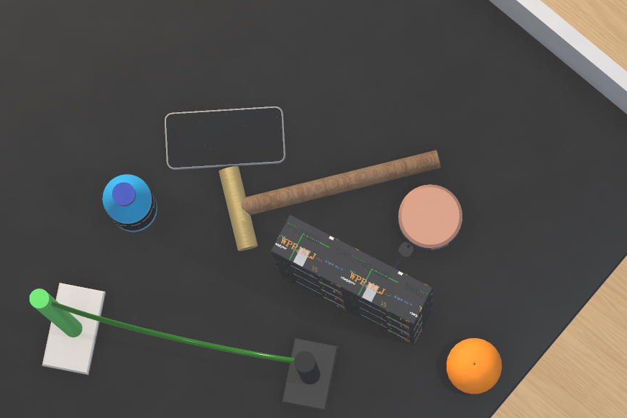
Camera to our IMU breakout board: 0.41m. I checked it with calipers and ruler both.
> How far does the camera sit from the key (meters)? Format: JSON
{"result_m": 4.4}
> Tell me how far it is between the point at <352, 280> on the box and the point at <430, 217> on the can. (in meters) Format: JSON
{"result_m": 0.3}
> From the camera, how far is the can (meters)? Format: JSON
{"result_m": 4.4}
